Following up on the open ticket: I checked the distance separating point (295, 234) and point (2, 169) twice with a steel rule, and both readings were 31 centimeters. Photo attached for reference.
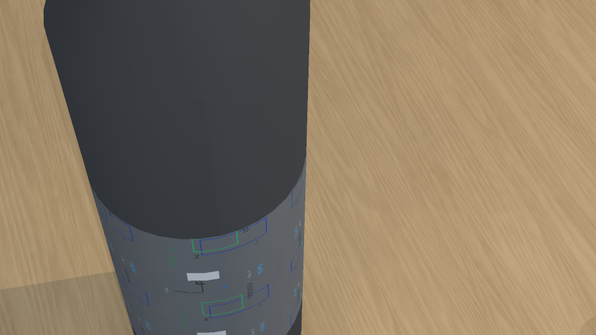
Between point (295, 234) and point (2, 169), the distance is 31 centimeters.
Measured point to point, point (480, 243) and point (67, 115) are 33.9 centimeters apart.
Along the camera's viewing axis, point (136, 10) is 33.4 centimeters out.
